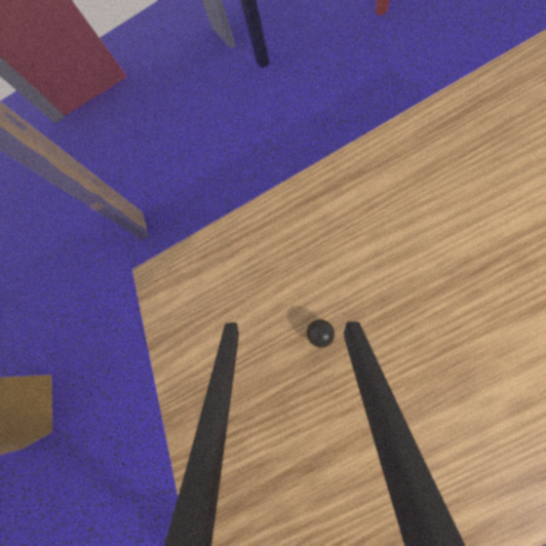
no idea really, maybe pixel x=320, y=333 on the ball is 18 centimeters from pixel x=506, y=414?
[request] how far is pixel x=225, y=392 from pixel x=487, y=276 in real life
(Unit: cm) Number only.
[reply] 38.5
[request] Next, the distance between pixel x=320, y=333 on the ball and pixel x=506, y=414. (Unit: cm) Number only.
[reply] 22.2
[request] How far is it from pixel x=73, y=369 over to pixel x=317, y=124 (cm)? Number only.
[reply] 192
